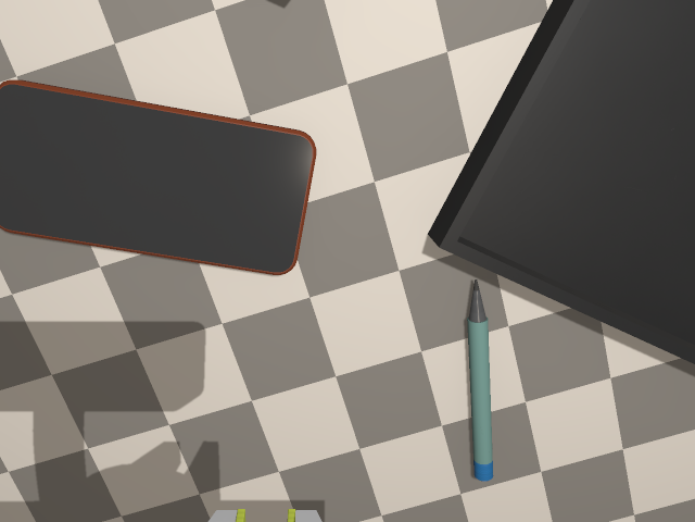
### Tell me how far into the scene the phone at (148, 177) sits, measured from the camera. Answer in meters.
About 0.282 m

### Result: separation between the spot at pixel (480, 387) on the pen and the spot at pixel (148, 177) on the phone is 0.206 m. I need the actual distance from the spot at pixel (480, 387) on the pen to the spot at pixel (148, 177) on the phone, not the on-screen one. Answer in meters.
0.206 m

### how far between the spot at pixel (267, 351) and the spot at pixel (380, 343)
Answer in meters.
About 0.062 m

